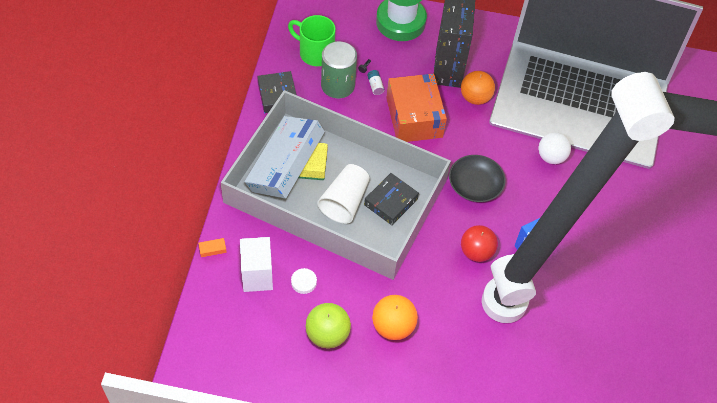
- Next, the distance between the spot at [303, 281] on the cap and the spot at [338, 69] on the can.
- about 0.5 m
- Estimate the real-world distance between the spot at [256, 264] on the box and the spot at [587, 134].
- about 0.8 m
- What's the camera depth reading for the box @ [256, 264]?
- about 1.8 m
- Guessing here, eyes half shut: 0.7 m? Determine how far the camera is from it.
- about 1.8 m
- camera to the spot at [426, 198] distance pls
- about 2 m
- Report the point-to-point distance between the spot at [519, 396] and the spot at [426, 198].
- about 0.4 m
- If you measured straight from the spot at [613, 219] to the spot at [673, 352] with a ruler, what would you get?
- about 0.3 m
